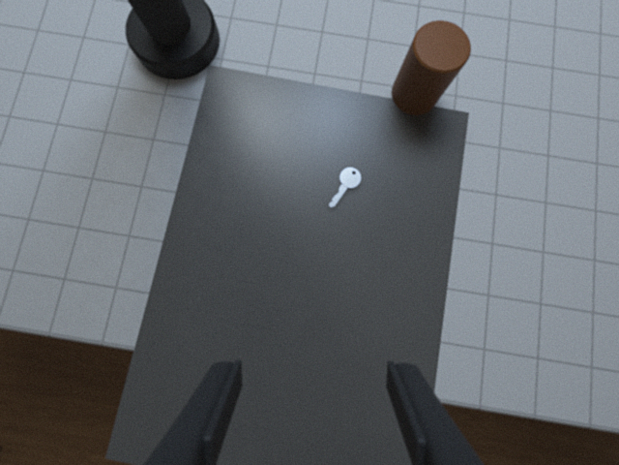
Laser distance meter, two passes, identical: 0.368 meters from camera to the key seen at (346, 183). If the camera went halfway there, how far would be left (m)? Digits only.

0.184

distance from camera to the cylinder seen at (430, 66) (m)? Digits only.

0.305

